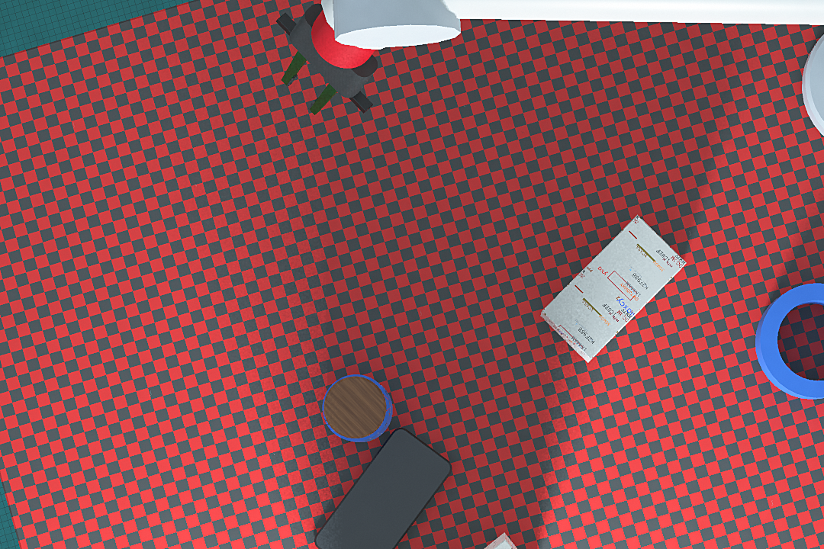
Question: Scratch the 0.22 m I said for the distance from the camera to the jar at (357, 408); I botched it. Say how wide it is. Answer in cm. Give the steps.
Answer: Depth ≈ 241.3 cm
Opposite edges: (323, 408), (392, 408)
Size in the image = 392 - 323 = 69 px
Focal length ≈ 2620 px
Real size = depth · size in the image / focal length = 241.3 · 69 / 2620 = 6.4 cm
